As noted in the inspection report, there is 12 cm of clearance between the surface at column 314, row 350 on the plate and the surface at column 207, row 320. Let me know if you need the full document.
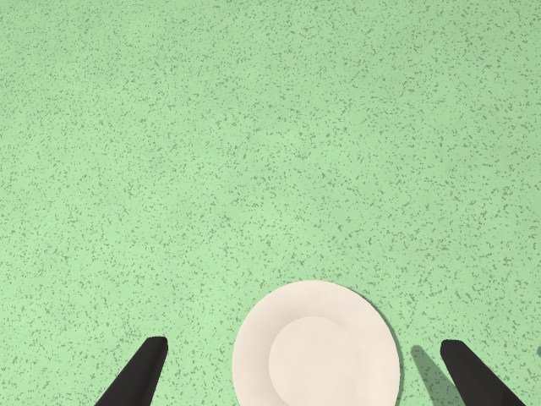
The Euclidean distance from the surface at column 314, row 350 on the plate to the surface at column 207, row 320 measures 12 cm.
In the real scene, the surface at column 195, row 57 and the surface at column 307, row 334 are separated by 38.5 cm, point to point.
